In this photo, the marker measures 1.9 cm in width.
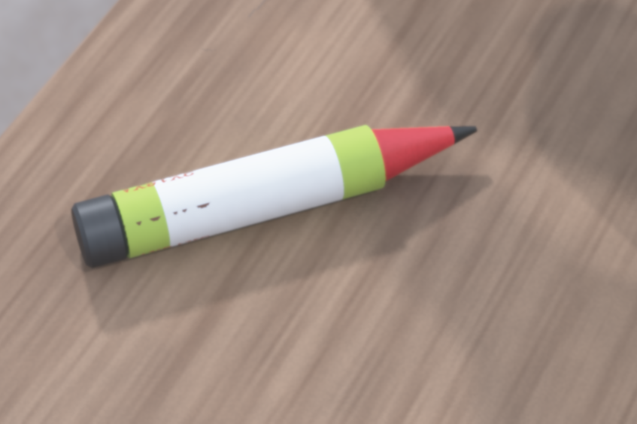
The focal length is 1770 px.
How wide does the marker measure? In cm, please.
1.9 cm
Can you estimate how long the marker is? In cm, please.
12.3 cm
